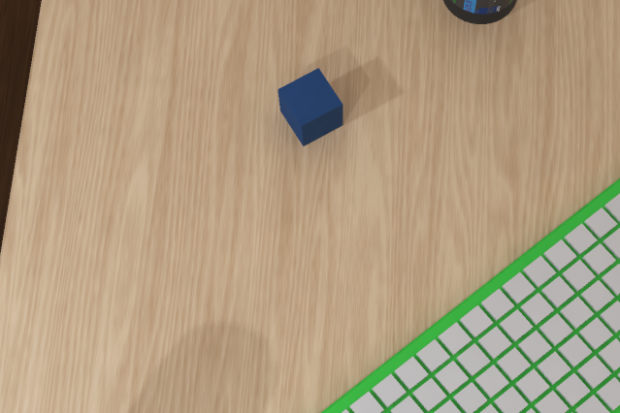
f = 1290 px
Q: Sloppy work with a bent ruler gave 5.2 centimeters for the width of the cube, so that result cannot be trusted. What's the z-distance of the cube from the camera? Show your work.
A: True size ≈ 4.1 cm
Edges: (286, 120), (335, 93)
Size in pixels = √((335 - 286)² + (120 - 93)²) = 56 px
Depth = focal length · true size / size in pixels = 1290 · 4.1 / 56 = 94.4 cm
